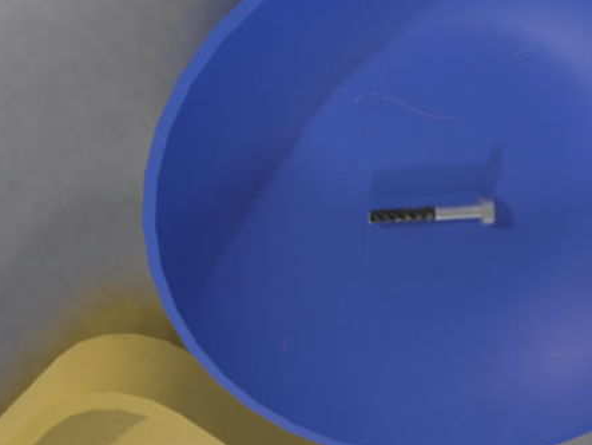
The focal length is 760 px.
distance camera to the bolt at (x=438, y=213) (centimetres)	20
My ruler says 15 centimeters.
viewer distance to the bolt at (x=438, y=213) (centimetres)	15
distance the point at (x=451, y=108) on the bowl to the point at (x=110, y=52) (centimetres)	7
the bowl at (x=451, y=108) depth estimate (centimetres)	14
